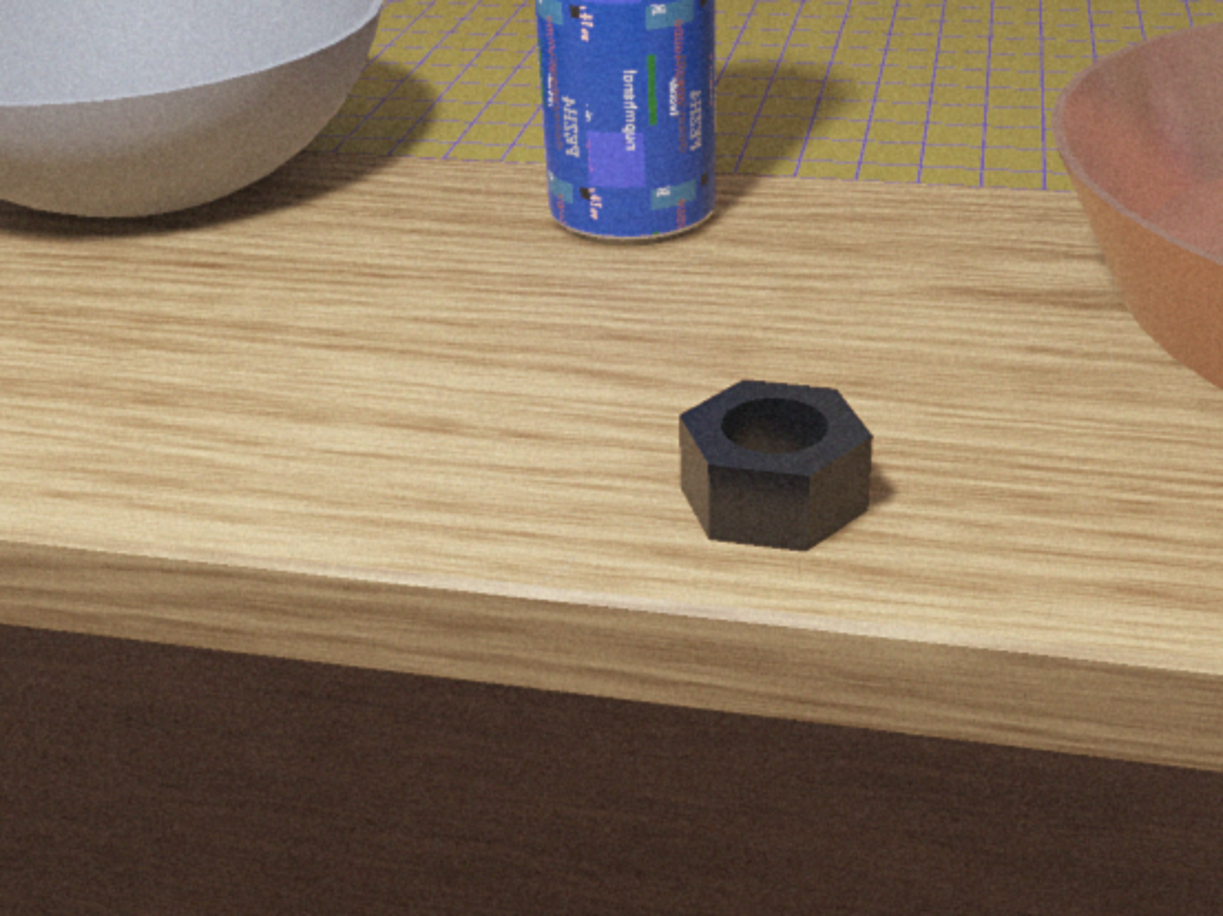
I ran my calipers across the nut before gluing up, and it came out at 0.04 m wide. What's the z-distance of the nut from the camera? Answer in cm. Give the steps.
Real size ~ 4.0 cm (as stated)
Edges: (680, 455), (869, 475)
Size in the image = sqrt((869 - 680)**2 + (475 - 455)**2) = 190 px
Focal length ~ 1550 px
Distance = focal length * real size / size in the image = 1550 * 4.0 / 190 = 32.6 cm
